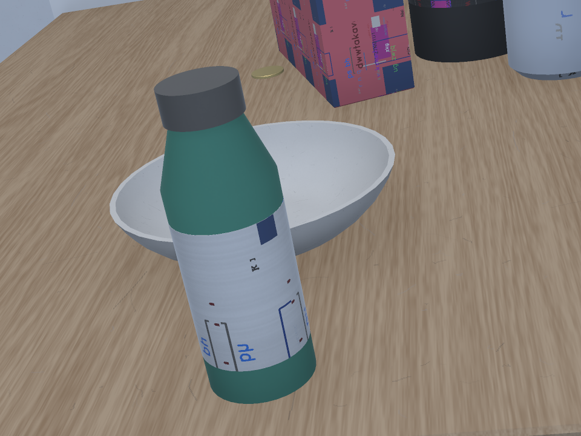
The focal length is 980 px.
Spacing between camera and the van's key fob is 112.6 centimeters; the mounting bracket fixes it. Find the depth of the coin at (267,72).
75.8 centimeters

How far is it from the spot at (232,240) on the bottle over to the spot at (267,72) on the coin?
43.2 centimeters

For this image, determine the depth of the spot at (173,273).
48.3 centimeters

